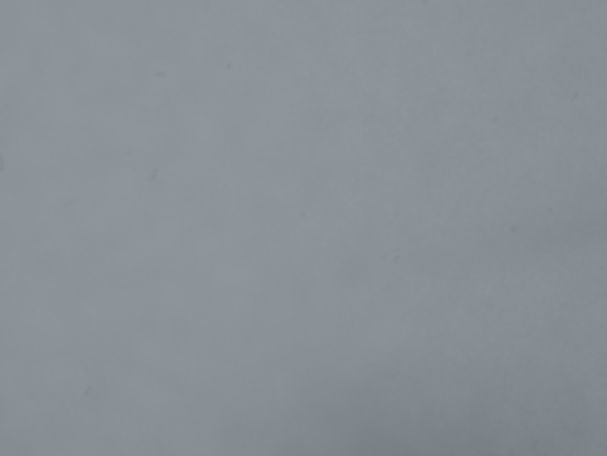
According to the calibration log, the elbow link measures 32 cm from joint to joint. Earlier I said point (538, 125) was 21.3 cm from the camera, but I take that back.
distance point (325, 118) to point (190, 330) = 6.4 cm
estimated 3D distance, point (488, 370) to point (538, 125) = 7.6 cm
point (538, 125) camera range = 19.5 cm
